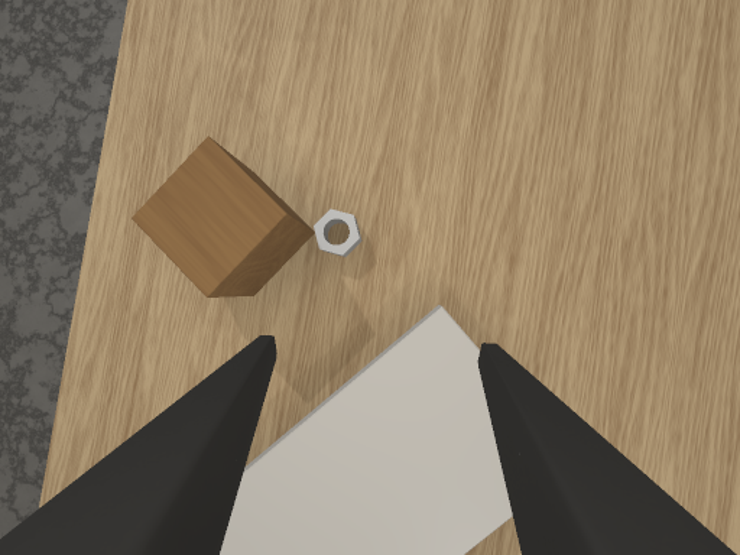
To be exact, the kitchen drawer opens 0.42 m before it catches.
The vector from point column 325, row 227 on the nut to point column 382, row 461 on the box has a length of 0.142 m.
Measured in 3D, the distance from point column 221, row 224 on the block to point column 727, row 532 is 0.331 m.
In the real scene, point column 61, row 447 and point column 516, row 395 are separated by 0.308 m, point to point.
